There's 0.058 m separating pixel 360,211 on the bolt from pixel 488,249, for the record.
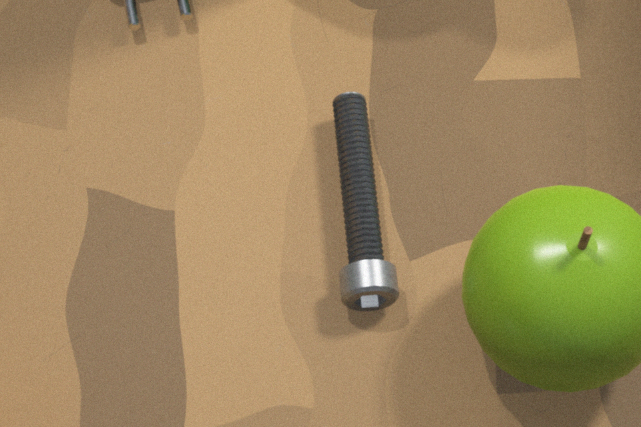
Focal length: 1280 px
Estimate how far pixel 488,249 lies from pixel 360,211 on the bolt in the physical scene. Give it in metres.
According to the information above, 0.058 m.
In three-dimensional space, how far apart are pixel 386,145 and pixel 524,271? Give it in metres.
Straight line: 0.1 m.
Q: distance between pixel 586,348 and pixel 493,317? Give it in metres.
I get 0.029 m.
